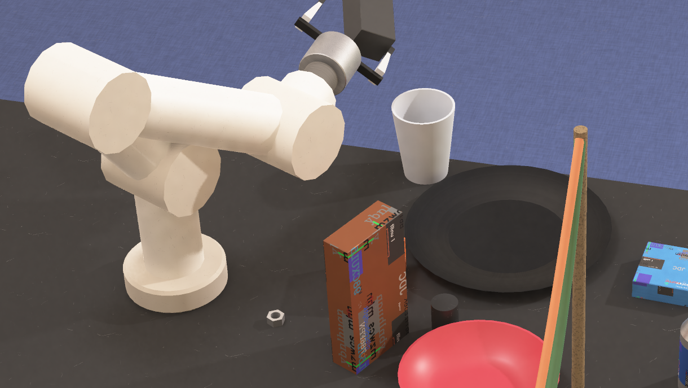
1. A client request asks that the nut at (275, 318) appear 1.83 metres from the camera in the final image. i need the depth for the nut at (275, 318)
That's 2.56 metres.
